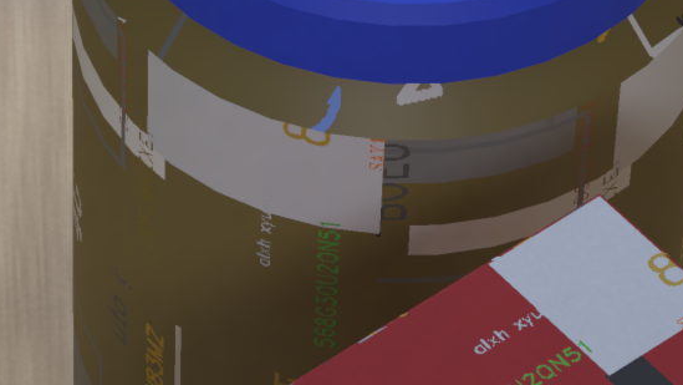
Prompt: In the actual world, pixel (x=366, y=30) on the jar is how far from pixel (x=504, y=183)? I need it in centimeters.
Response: That's roughly 3.3cm.

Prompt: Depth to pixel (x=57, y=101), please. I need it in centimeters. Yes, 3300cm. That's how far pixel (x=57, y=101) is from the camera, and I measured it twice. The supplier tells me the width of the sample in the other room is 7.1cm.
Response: 3300cm can't be right. It looks like about 99.2cm.

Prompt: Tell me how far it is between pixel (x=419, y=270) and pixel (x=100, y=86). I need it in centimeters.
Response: 5cm or so.

